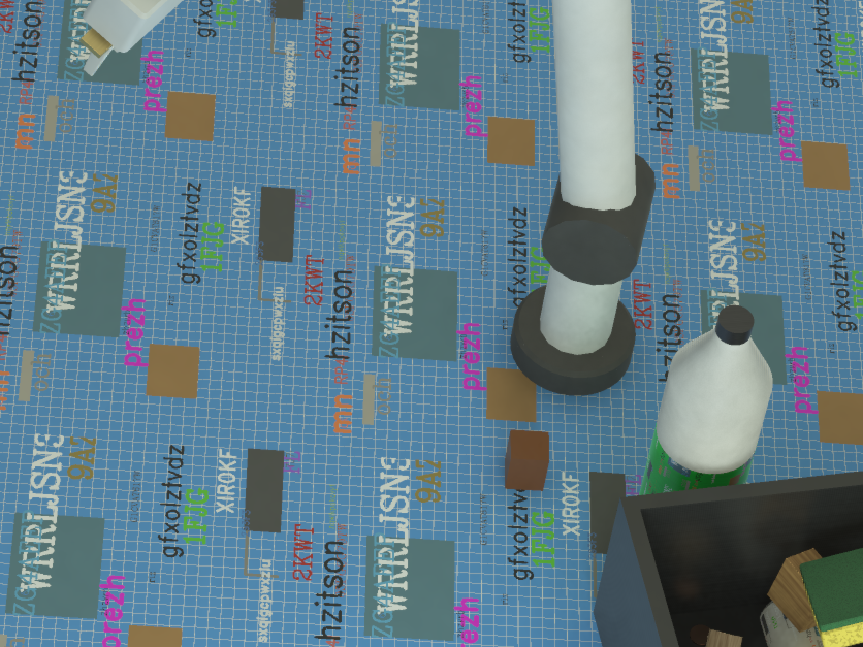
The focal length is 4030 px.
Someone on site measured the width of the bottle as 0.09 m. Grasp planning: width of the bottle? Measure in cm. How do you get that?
Actual span = 9.0 cm (as stated)
So the width is 9.0 cm.
